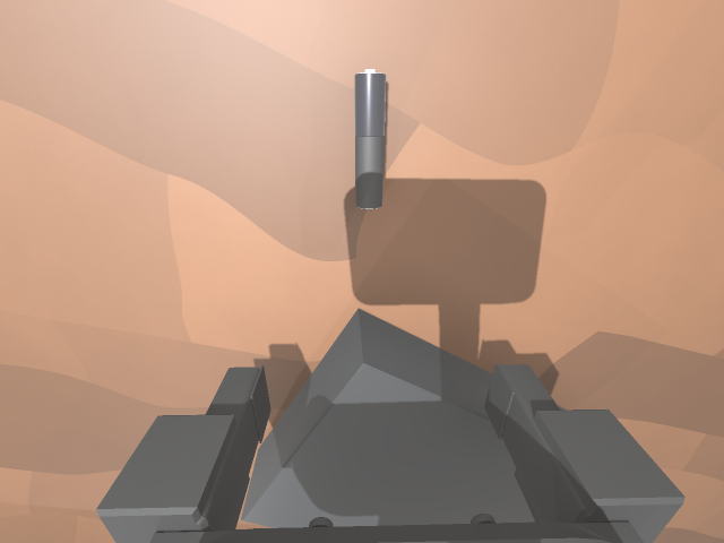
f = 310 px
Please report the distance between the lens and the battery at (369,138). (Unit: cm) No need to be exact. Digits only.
11

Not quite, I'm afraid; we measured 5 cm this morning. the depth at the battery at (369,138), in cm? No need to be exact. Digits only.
5

